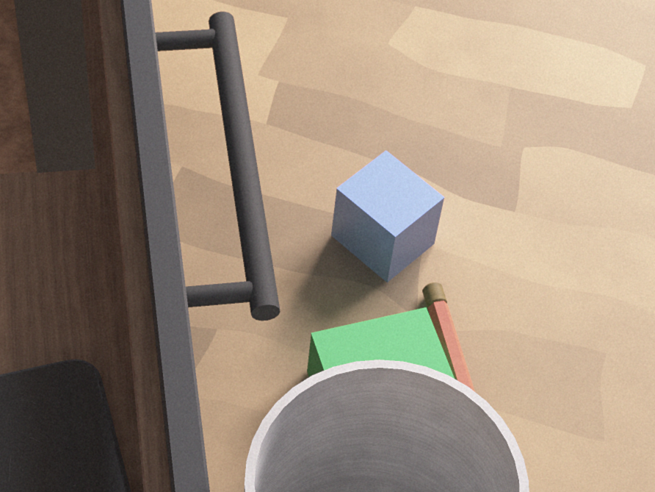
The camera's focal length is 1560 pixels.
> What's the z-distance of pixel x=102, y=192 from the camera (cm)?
64.4 cm
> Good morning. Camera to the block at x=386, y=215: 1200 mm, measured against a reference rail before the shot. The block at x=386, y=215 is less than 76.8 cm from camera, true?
no
